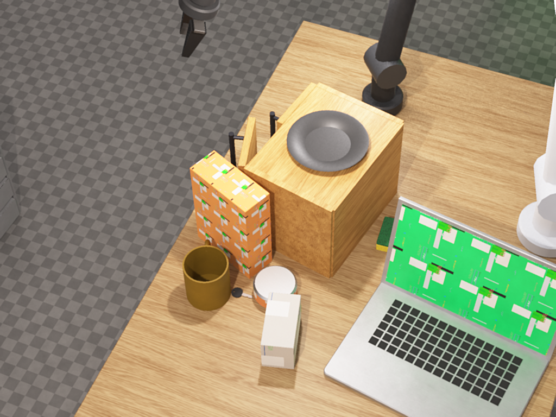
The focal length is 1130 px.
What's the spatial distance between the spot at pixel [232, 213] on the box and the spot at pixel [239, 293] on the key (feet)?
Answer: 0.6 feet
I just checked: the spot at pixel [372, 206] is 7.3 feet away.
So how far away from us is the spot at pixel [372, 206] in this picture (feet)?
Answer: 7.3 feet
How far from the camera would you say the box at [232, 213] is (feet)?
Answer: 6.8 feet
